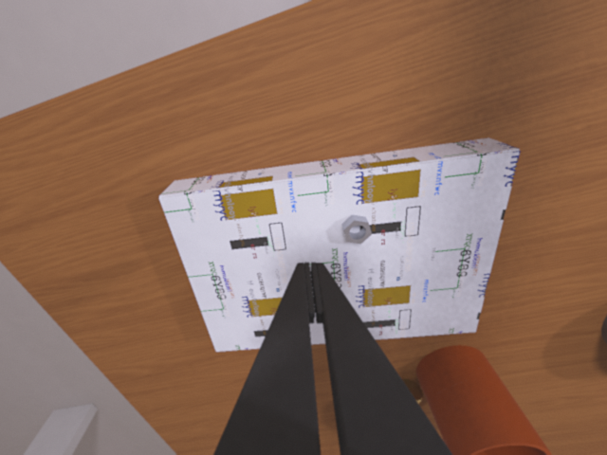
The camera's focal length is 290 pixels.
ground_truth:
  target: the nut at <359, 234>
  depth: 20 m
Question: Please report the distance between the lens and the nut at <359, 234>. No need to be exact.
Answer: It looks closer to 20 centimeters, so I'd double-check that 20 m.

